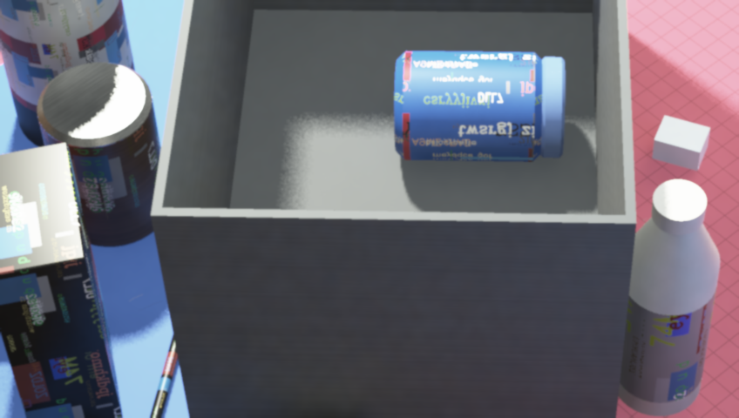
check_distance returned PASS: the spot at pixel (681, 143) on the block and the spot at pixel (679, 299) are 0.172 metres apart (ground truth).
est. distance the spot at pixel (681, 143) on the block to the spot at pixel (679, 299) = 0.172 metres
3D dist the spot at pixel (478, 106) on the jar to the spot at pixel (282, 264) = 0.198 metres
